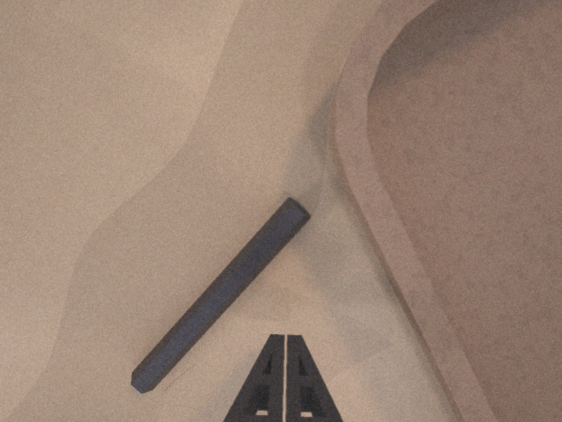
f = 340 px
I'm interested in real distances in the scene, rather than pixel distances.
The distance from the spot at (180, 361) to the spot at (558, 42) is 155 mm.
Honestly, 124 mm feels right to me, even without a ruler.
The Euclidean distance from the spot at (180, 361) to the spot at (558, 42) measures 155 mm.
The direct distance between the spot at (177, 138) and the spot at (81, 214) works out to 43 mm.
